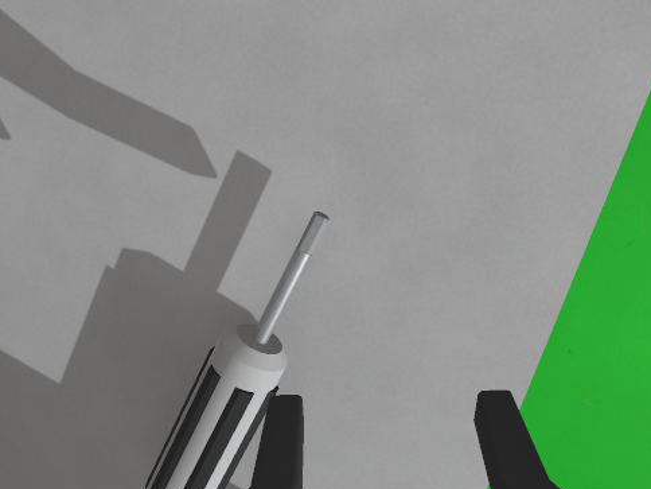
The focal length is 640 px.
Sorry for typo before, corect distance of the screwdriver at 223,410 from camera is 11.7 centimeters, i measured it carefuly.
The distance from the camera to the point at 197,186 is 12.3 centimeters.
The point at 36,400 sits 14.4 centimeters from the camera.
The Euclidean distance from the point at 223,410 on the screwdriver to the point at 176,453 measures 1.5 centimeters.
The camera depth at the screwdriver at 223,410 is 11.7 centimeters.
